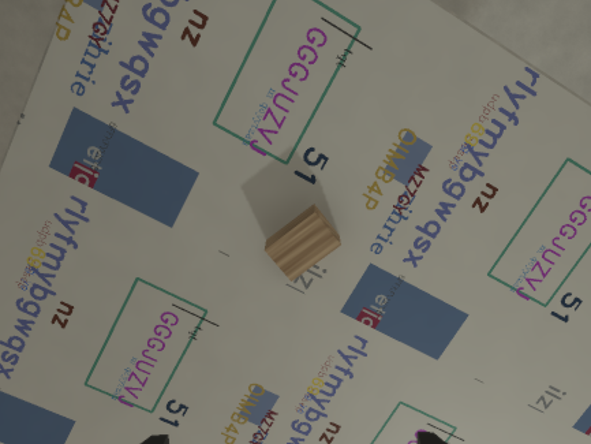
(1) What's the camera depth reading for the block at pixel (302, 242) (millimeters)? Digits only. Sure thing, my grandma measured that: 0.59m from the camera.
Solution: 590
